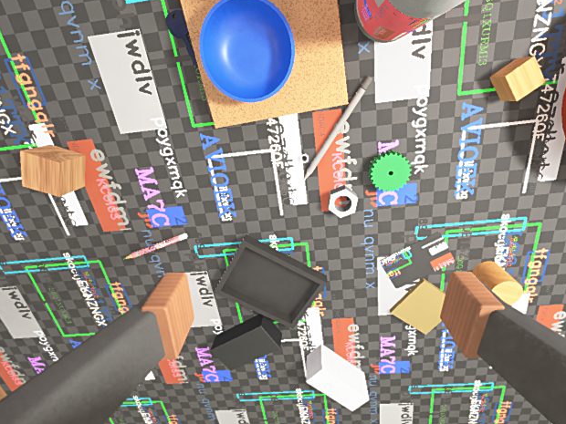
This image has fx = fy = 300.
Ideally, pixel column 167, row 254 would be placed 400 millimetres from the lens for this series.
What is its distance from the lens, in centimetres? 42.3 cm.
